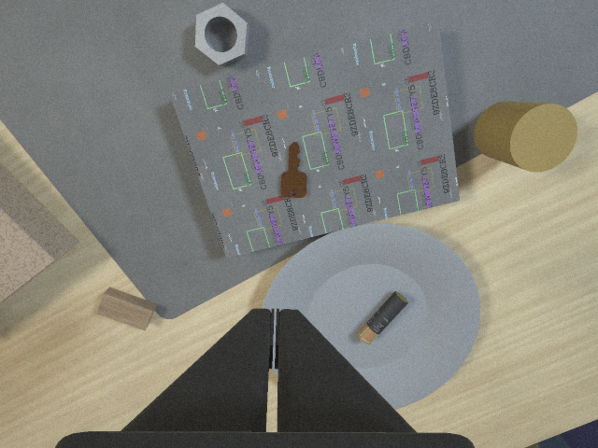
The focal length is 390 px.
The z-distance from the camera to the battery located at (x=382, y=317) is 327 millimeters.
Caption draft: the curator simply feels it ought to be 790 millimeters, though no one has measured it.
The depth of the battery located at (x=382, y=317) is 327 millimeters.
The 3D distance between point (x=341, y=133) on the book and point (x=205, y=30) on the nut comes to 111 millimeters.
